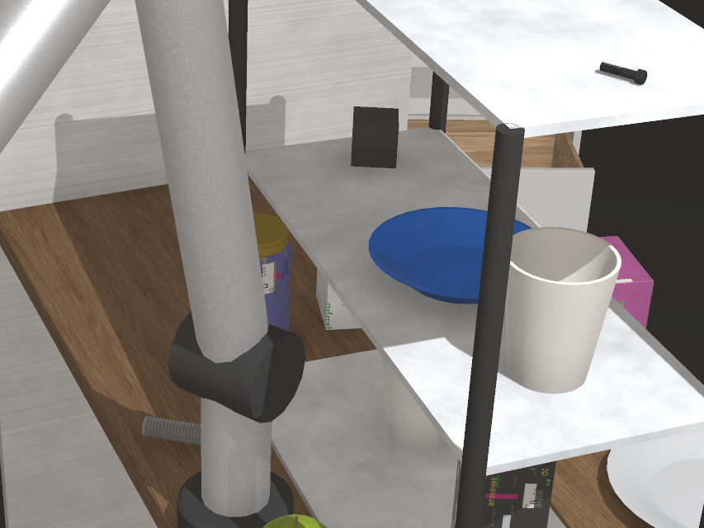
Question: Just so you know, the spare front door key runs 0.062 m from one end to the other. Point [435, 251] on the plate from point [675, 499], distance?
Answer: 0.348 m

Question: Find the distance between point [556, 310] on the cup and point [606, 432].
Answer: 0.091 m

